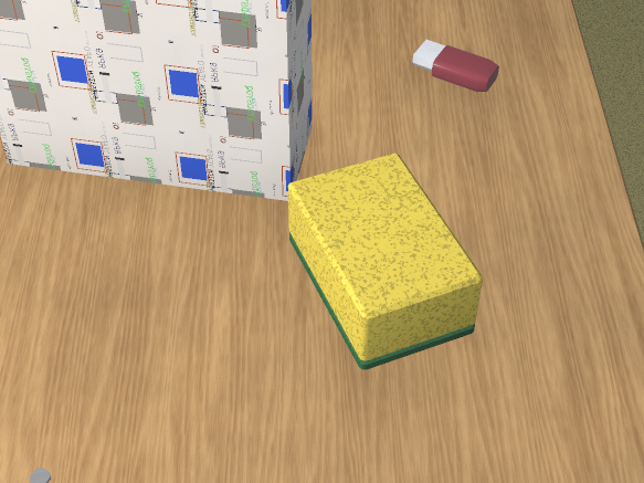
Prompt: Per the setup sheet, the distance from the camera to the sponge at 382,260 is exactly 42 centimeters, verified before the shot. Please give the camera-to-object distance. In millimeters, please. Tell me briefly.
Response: Depth: 420 mm.

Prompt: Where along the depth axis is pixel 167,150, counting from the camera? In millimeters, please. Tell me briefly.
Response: 481 mm.

